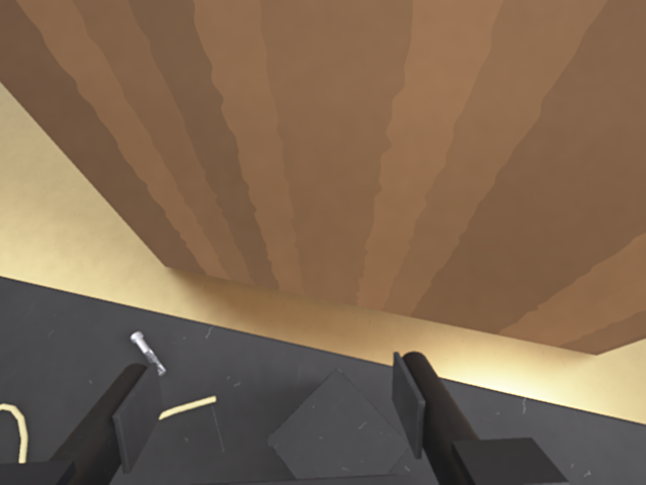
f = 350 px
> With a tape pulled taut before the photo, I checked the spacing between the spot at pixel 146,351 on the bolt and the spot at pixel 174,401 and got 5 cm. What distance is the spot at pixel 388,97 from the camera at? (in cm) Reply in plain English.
The camera is 53.4 cm from the spot at pixel 388,97.
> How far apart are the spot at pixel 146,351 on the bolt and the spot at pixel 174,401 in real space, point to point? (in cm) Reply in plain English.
Straight line: 5 cm.
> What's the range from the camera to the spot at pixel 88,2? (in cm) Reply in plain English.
That's 49.6 cm.
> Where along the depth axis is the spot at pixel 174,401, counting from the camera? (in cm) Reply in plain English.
The depth is 28.4 cm.
